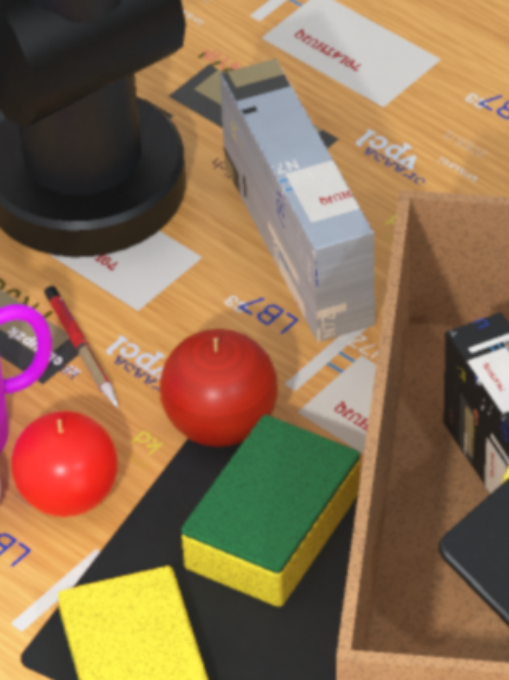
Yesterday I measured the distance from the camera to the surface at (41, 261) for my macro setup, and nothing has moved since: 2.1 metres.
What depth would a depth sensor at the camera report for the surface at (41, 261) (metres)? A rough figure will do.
2.1 metres
